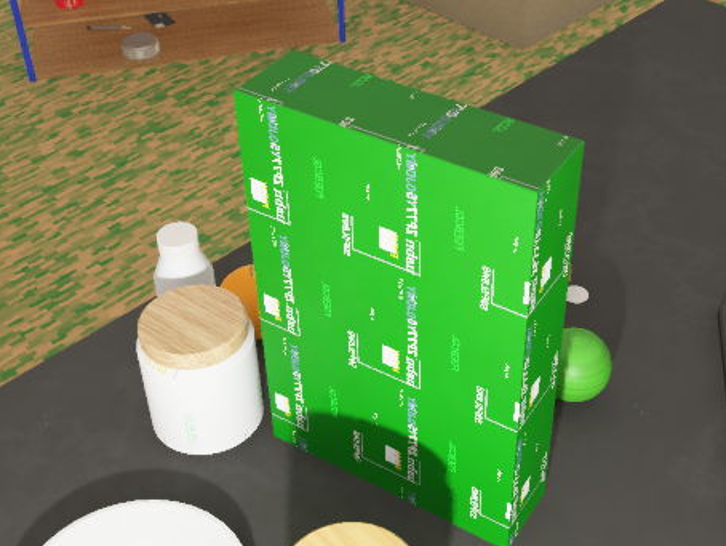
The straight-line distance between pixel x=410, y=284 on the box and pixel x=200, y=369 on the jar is 192 mm.
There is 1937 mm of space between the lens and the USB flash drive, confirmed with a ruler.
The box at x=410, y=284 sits 648 mm from the camera.
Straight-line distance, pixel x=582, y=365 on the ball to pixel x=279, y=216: 272 mm.
